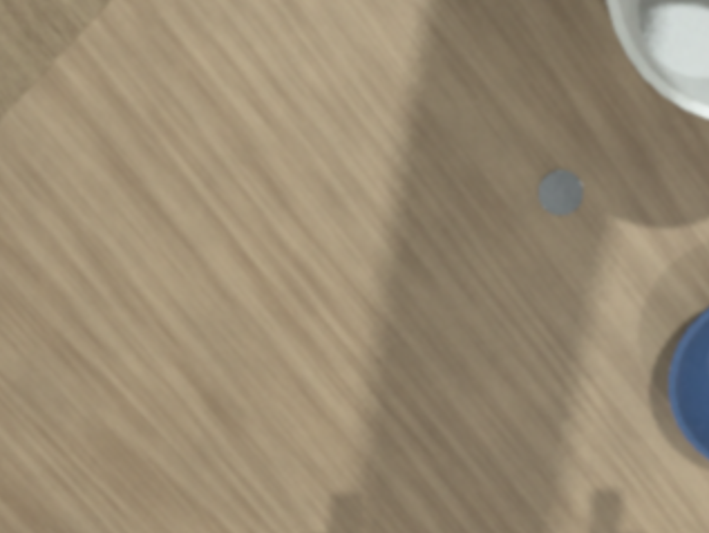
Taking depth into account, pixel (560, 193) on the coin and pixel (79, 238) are 24.4 cm apart.
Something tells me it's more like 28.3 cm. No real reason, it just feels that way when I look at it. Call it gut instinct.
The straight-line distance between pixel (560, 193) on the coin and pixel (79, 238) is 24.4 cm.
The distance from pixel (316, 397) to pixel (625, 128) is 20.2 cm.
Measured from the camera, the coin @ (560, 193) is 31.4 cm away.
